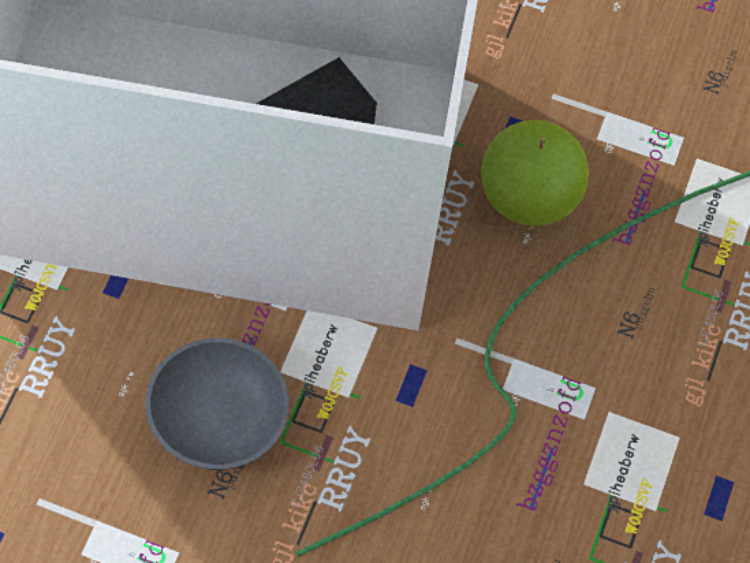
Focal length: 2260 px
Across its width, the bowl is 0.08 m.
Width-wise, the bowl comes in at 0.08 m.
